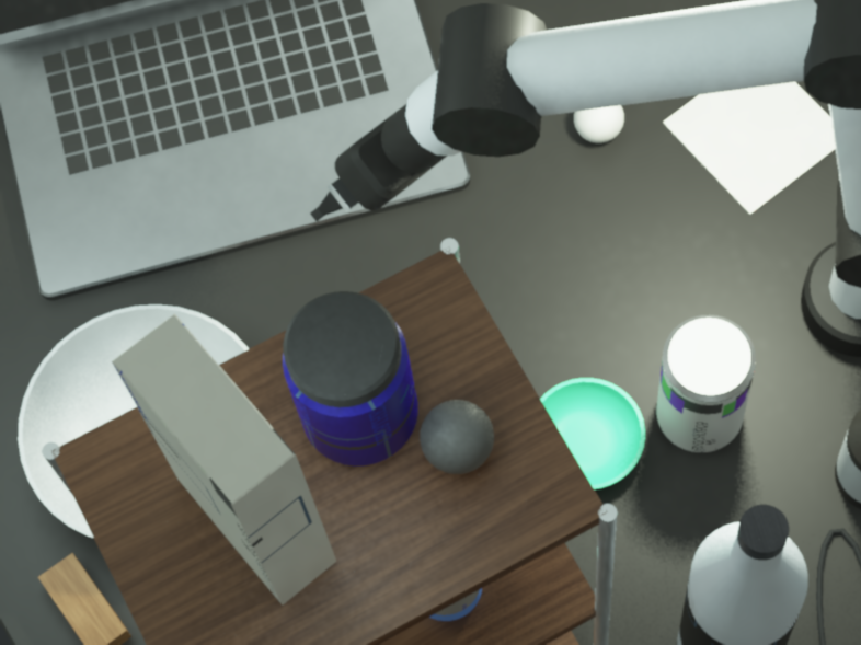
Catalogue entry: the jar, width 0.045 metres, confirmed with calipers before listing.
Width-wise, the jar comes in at 0.045 metres.
